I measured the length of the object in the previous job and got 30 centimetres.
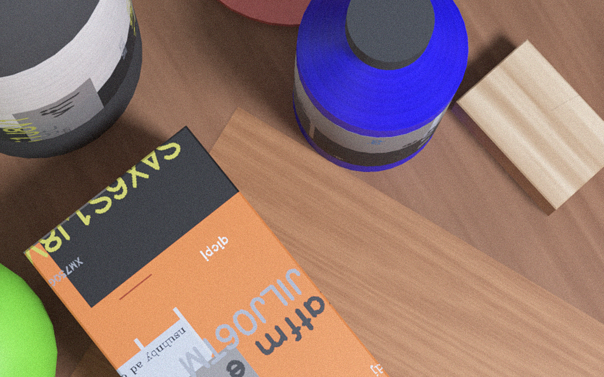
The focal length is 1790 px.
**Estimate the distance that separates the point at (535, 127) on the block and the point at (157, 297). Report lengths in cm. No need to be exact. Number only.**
17

